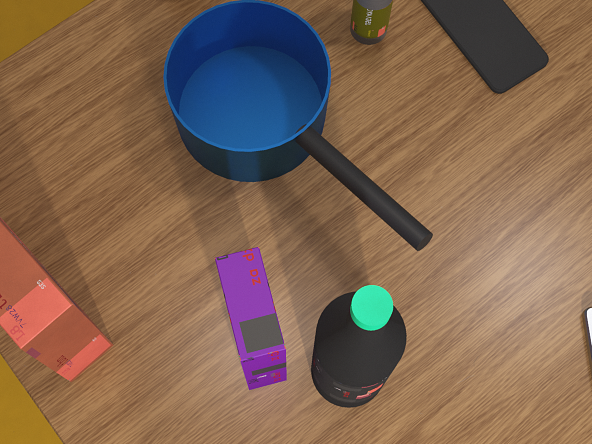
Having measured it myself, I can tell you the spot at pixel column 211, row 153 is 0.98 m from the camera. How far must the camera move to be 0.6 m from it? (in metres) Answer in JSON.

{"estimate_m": 0.38}

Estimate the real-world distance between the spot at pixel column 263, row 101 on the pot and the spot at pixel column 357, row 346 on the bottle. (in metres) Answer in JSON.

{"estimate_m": 0.397}

